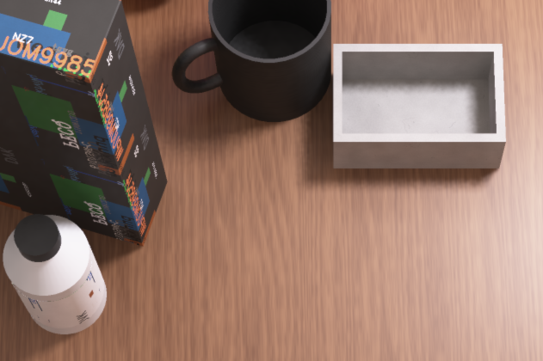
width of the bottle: 58 millimetres.
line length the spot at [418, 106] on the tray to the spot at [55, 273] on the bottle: 325 millimetres.
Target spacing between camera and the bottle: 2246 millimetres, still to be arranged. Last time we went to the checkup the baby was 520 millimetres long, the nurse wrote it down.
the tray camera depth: 1226 millimetres.
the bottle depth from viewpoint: 1078 millimetres.
